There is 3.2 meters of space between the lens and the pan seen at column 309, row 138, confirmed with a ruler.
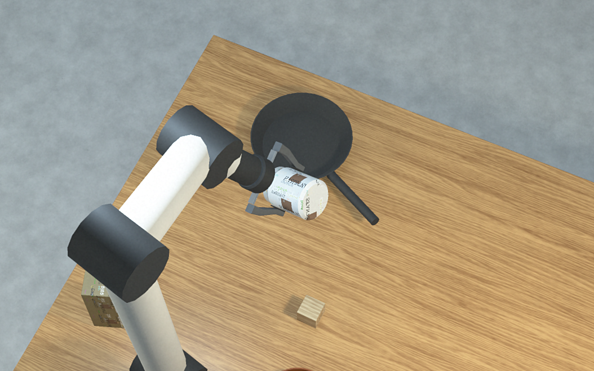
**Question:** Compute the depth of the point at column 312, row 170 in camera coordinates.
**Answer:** about 3.16 meters

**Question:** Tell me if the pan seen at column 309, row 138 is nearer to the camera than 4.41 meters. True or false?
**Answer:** true

